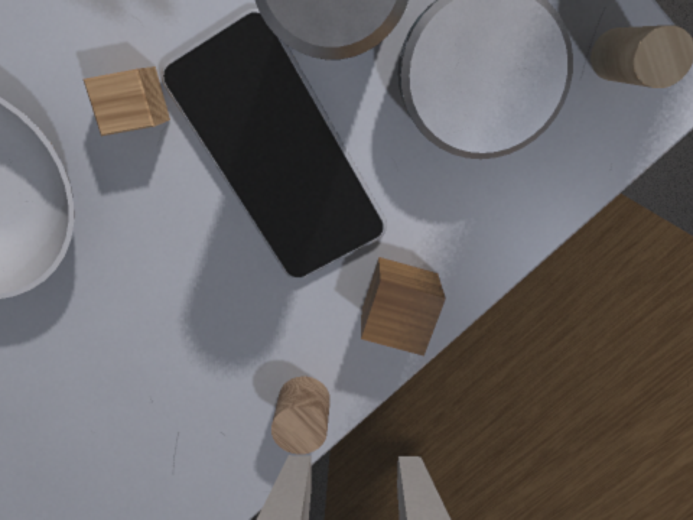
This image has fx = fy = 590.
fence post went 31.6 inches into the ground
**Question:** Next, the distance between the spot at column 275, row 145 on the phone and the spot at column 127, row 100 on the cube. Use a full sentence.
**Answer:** A string stretched from the spot at column 275, row 145 on the phone to the spot at column 127, row 100 on the cube would measure 3.1 inches.

